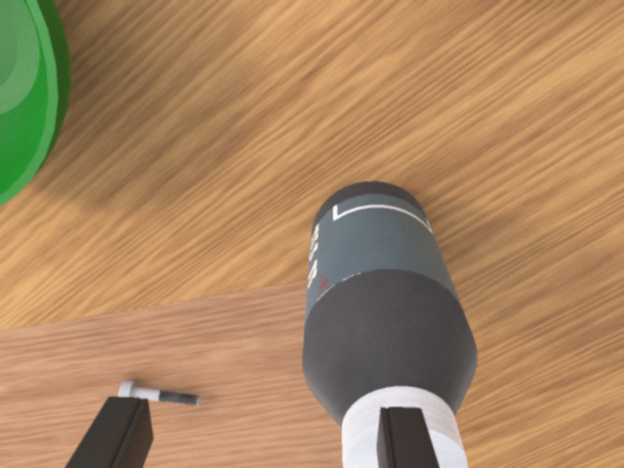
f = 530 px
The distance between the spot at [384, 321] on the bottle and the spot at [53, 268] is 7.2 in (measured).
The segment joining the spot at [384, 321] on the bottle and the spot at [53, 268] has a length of 7.2 in.
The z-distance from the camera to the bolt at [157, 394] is 11 in.
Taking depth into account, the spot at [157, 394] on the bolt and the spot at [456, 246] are 6.8 in apart.
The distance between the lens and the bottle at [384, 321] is 5.7 in.
